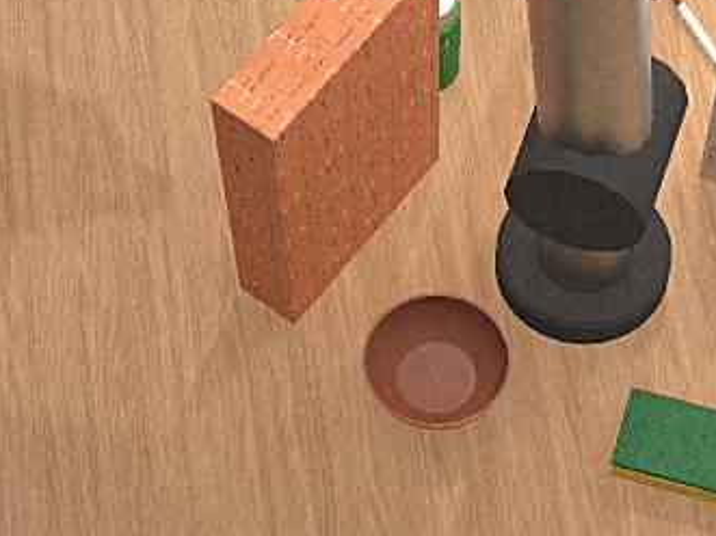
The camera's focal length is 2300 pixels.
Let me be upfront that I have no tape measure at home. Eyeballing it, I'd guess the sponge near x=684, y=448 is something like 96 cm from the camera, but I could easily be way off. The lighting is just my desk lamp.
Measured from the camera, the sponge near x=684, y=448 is 173 cm away.
